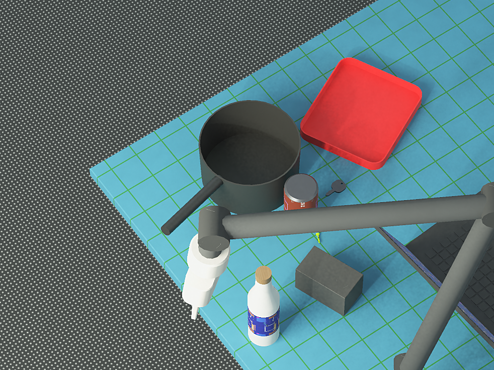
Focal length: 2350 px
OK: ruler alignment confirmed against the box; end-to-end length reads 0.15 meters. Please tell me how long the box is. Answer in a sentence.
The stated value is 0.15 meters.
